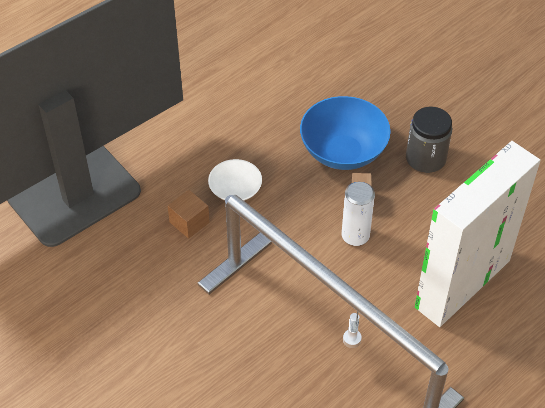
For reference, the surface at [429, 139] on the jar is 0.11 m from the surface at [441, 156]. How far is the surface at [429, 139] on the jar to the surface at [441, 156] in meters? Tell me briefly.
0.11 m, going by the figure you gave.
